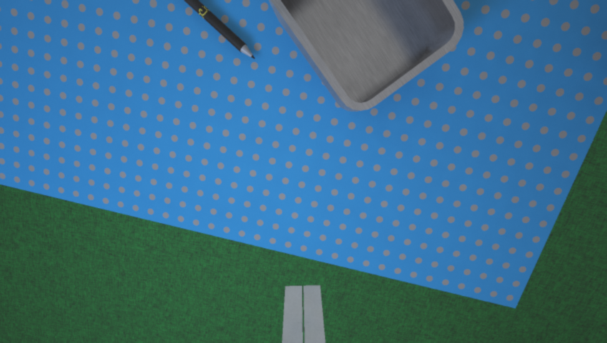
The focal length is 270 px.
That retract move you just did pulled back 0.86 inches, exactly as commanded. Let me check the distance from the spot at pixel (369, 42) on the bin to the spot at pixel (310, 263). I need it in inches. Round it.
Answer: 45 inches
